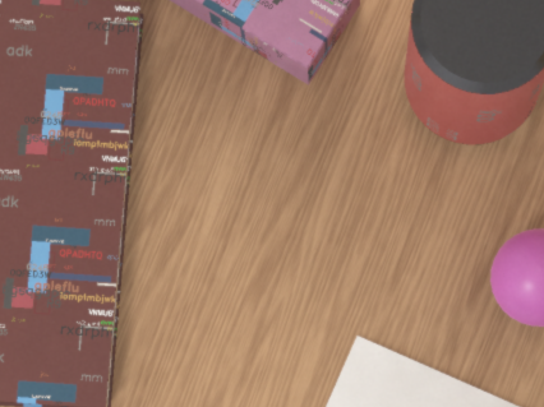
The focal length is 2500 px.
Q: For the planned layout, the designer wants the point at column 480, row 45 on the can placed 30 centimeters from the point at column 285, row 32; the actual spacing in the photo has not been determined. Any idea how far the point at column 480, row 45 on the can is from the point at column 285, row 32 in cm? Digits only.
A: 12.5
